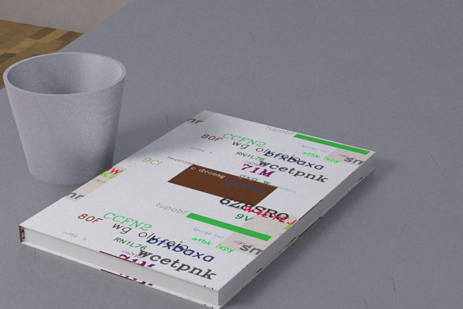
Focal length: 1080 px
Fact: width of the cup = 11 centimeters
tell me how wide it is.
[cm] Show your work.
Real span ≈ 11.0 cm (as stated)
There's nothing to calculate: the width is 11.0 cm.
